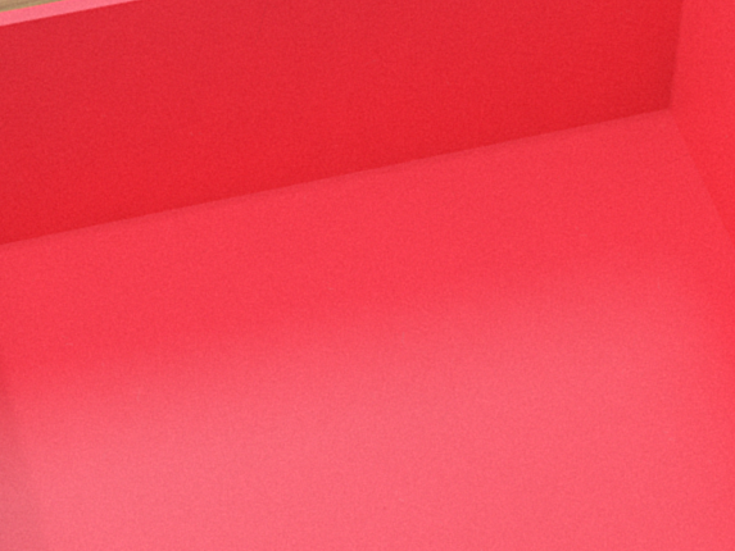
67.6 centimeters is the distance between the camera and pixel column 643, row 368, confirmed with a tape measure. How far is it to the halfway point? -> 33.8 centimeters
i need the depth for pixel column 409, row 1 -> Around 67.4 centimeters
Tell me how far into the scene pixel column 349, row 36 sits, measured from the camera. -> Around 67.8 centimeters
